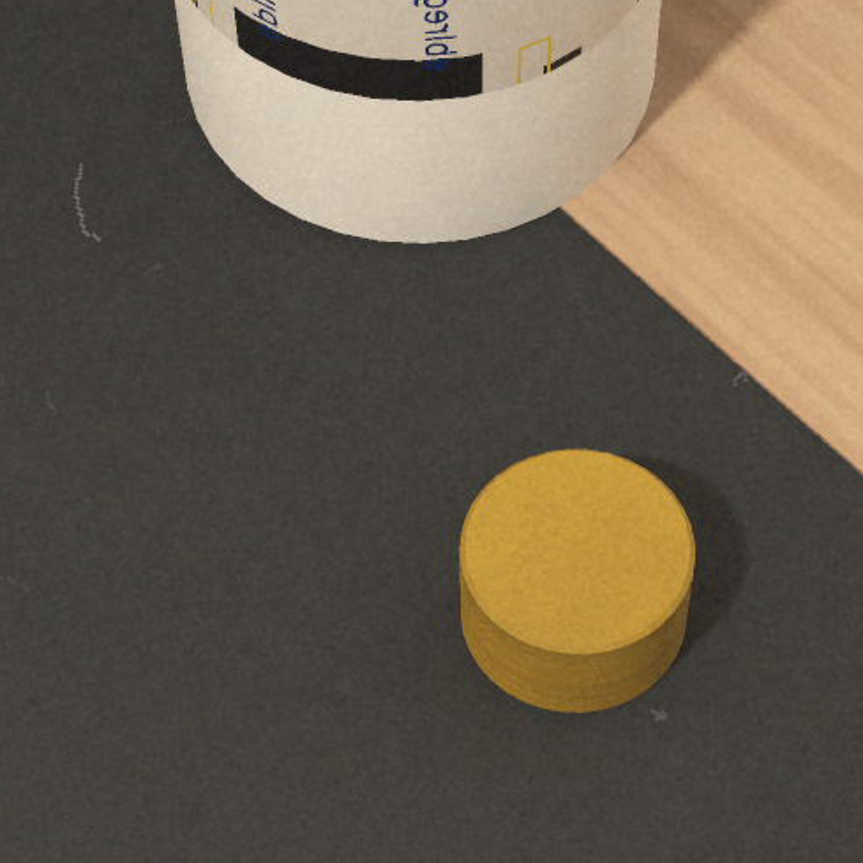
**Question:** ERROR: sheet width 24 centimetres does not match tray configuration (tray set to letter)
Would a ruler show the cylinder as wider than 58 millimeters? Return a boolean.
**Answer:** False

